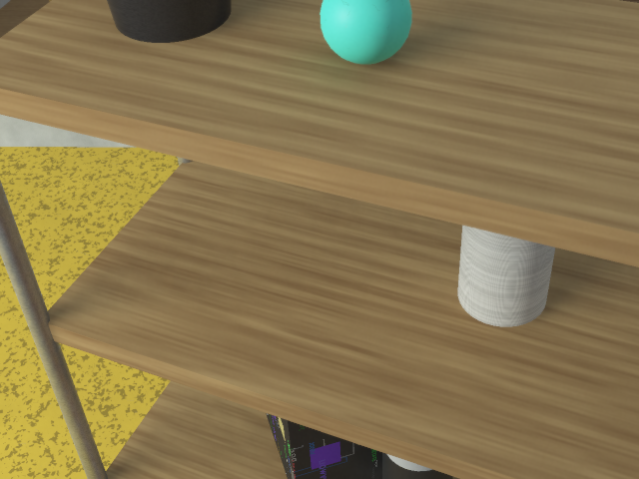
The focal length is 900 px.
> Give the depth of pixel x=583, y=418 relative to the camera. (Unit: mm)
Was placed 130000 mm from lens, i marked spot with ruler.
130000 mm can't be right. It looks like about 446 mm.
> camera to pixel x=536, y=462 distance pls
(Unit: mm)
429 mm.
